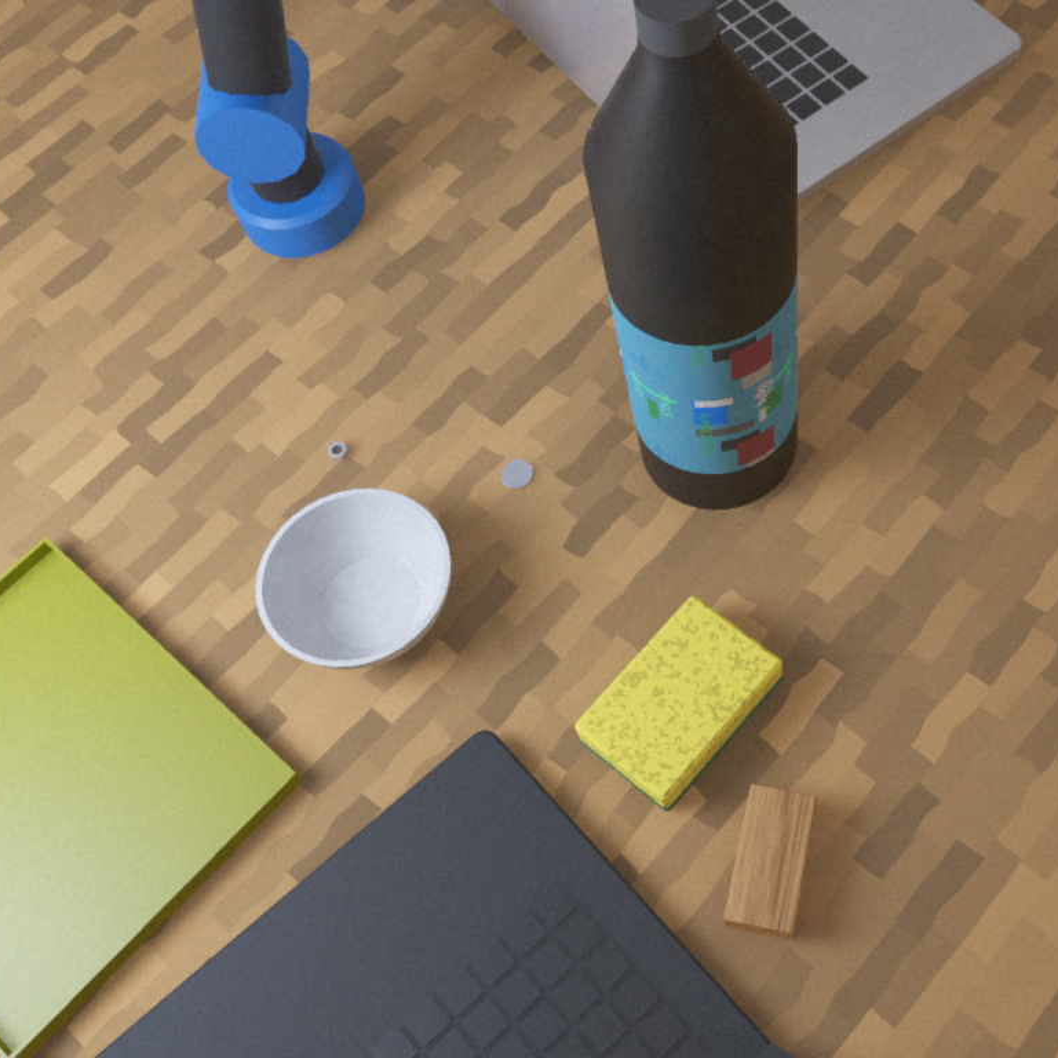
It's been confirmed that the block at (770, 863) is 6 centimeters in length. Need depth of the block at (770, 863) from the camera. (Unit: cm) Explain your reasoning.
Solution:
Real size = 6.0 cm (your figure)
Endpoints: (757, 933), (784, 791)
Size in pixels = √((784 - 757)² + (933 - 791)²) = 145 px
Focal length ≈ 1370 px
Distance = focal length · real size / size in pixels = 1370 · 6.0 / 145 = 56.7 cm
